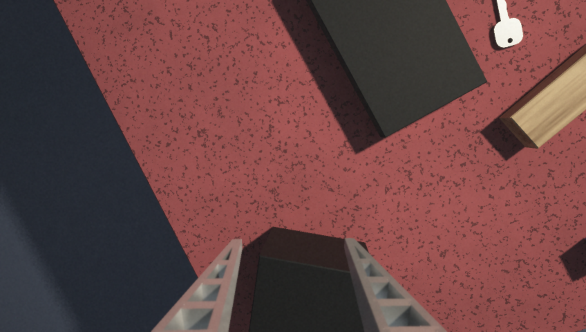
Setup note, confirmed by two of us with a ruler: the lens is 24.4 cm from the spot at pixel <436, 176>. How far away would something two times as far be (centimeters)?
48.8 cm
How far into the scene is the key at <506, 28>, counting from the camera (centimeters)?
22.4 cm
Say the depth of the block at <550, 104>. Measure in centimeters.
21.7 cm
